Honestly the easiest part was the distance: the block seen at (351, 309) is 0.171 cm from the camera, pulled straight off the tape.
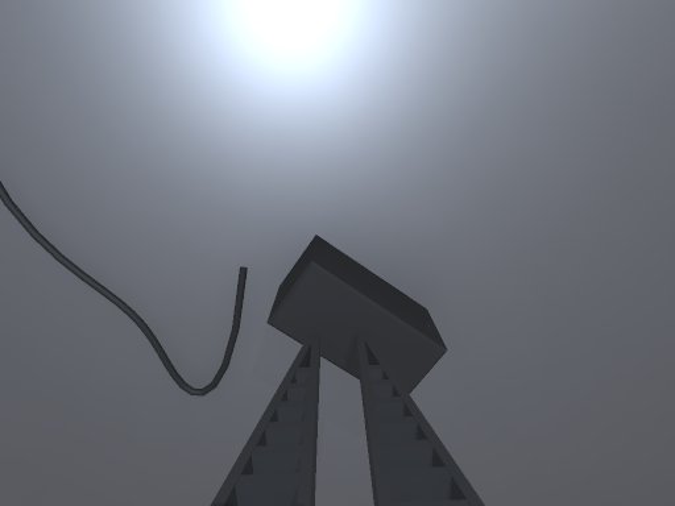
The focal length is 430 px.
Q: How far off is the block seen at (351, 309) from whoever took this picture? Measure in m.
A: I think there's been a mix-up: it looks like 0.171 meters, not 0.171 cm.
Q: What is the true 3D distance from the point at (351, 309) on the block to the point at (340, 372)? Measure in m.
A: Roughly 0.072 meters
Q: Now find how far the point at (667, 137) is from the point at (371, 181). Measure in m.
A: Roughly 0.136 meters
